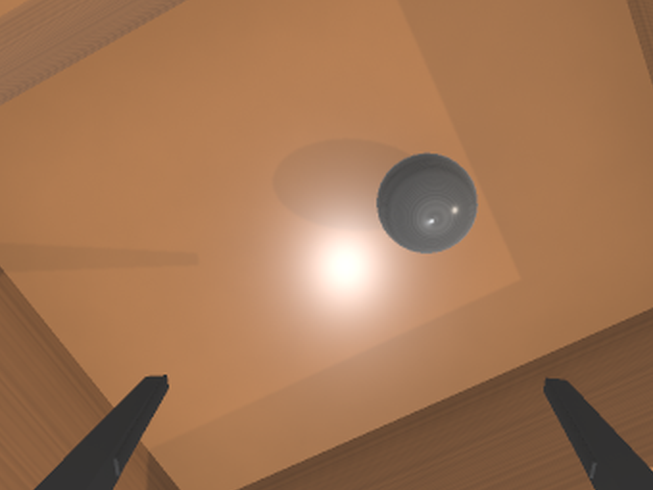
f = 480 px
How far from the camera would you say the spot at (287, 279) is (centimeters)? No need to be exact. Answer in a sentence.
It's roughly 22 centimeters from the lens.
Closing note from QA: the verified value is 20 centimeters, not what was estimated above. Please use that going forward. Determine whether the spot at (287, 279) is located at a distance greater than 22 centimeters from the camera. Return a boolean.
False
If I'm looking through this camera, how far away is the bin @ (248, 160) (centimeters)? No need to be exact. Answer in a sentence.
The camera is 18 centimeters from the bin @ (248, 160).
